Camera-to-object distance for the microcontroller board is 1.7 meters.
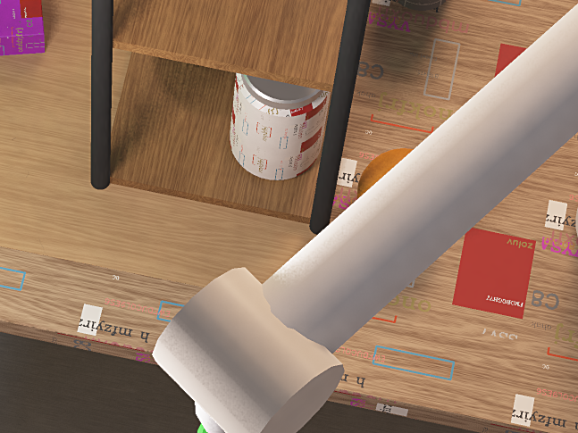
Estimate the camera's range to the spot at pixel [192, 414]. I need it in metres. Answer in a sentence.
Its depth is about 3.19 meters.
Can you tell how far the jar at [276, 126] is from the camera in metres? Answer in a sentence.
That's 2.4 meters.
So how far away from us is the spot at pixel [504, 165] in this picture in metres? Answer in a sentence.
It's about 1.89 meters away.
